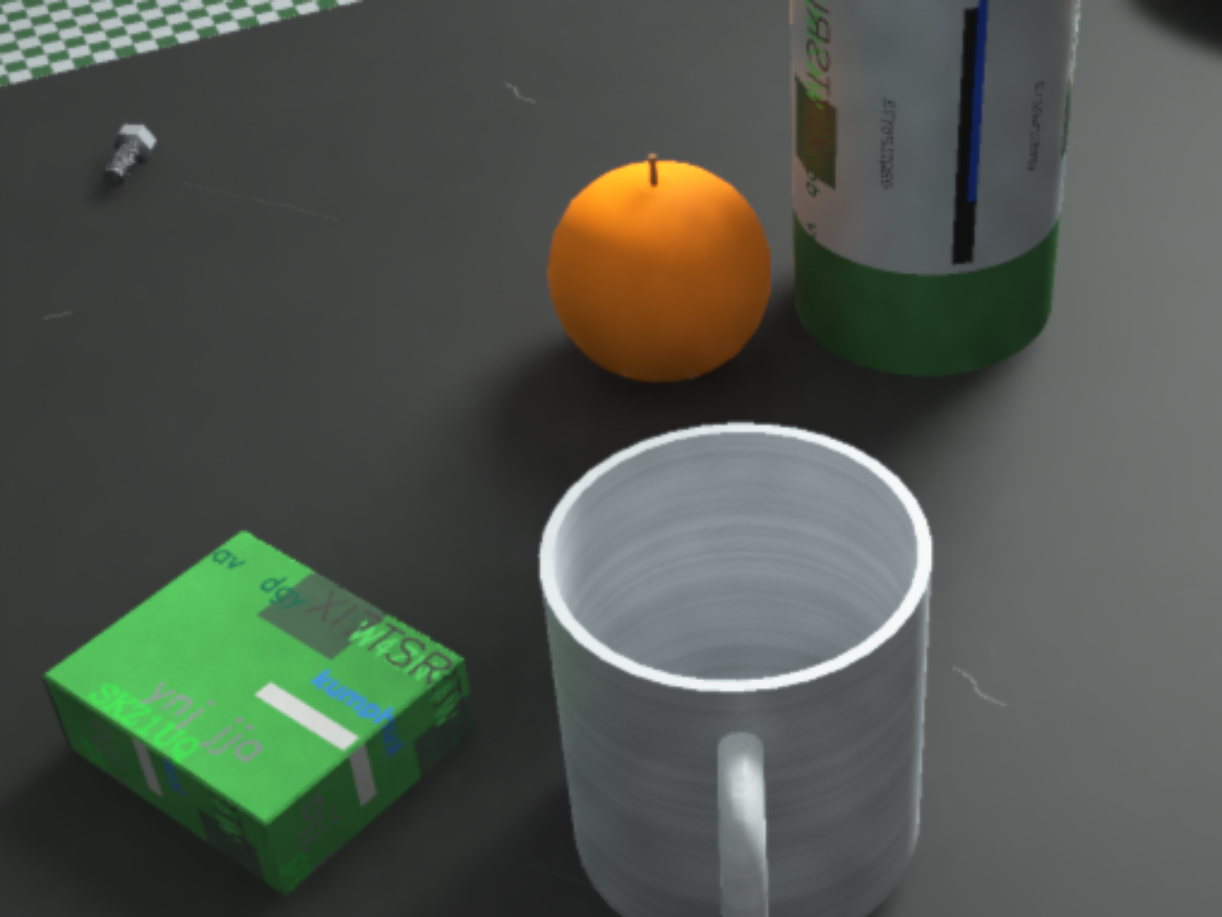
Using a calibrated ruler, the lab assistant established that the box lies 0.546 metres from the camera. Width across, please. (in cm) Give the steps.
Depth = 54.6 cm, as given
Edge pixels: (132, 610), (399, 794)
Size in the image = sqrt((399 - 132)**2 + (794 - 610)**2) = 324 px
Focal length ~ 2050 px
True size = depth * size in the image / focal length = 54.6 * 324 / 2050 = 8.6 cm
